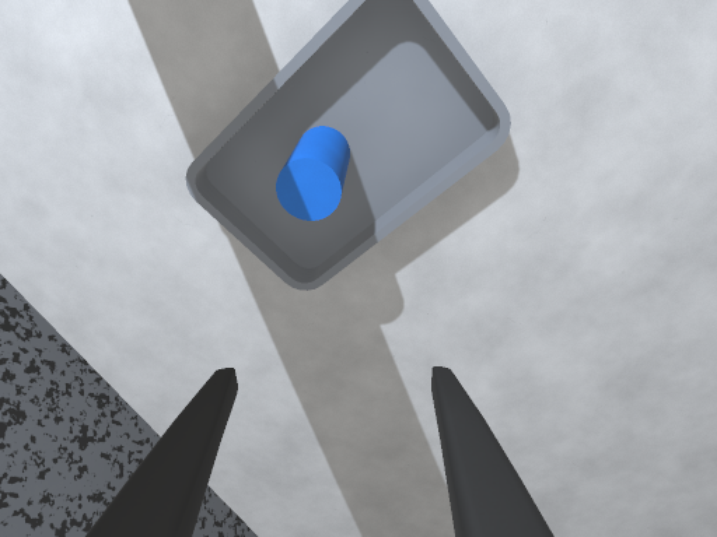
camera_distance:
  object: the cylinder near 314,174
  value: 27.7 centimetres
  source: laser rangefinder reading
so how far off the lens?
27.7 centimetres

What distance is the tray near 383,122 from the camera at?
33.7 centimetres

